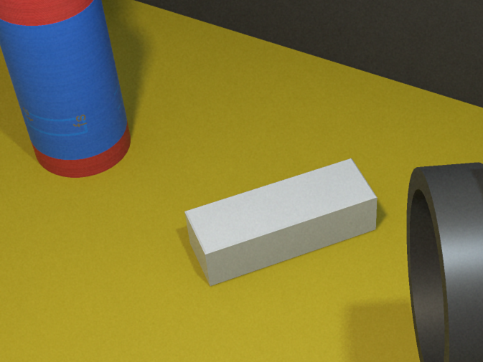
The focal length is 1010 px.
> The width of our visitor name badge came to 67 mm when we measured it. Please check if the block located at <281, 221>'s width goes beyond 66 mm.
no
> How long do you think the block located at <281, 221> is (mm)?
103 mm
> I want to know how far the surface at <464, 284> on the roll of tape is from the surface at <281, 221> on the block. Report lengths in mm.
215 mm
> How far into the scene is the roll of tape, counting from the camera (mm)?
346 mm
